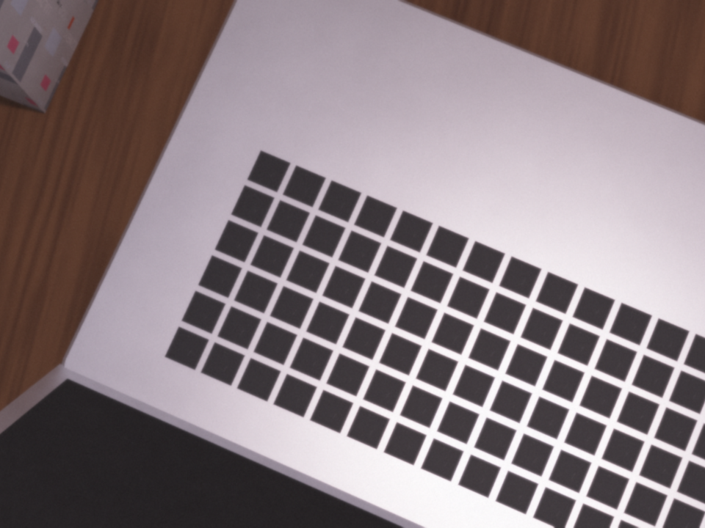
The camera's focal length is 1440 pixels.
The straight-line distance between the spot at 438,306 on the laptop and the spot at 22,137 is 0.226 metres.
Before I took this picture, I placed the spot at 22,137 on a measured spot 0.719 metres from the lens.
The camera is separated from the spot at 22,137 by 0.719 metres.
